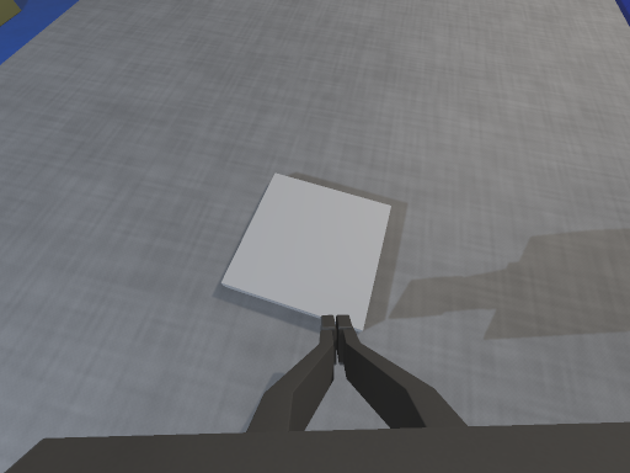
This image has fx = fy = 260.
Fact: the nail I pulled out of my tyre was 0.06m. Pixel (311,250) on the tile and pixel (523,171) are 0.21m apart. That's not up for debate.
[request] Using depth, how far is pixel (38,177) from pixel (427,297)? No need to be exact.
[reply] I get 0.32m.
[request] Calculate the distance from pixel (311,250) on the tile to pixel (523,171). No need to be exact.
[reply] It's 0.21m.
